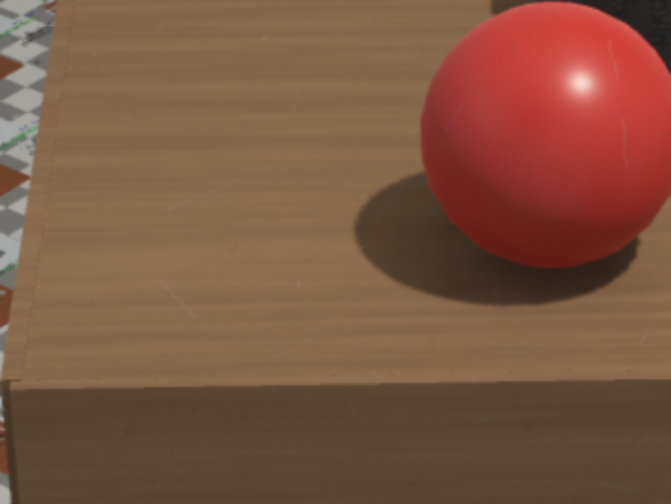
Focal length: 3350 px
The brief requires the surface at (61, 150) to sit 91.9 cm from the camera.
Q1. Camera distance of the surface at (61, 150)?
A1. About 91.1 cm.

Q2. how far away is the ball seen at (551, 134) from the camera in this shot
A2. About 81.2 cm.

